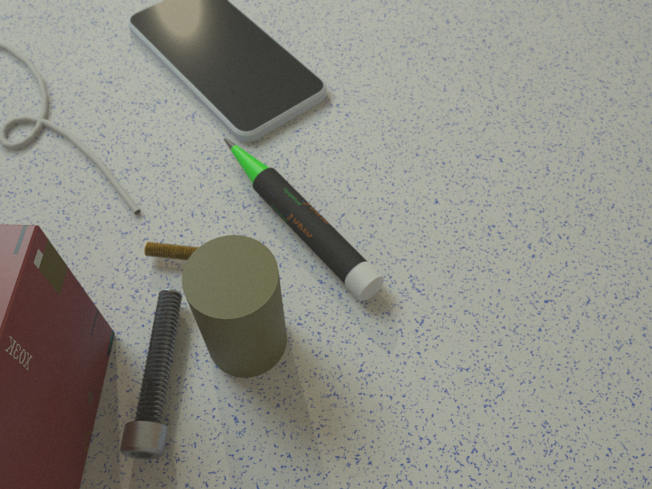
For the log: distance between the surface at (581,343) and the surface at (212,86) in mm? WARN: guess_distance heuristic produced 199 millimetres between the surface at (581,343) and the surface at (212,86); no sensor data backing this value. Around 261 millimetres
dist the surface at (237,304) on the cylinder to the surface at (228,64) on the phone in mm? Around 211 millimetres
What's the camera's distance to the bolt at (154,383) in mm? Around 271 millimetres
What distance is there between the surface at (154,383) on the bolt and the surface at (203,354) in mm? Around 29 millimetres
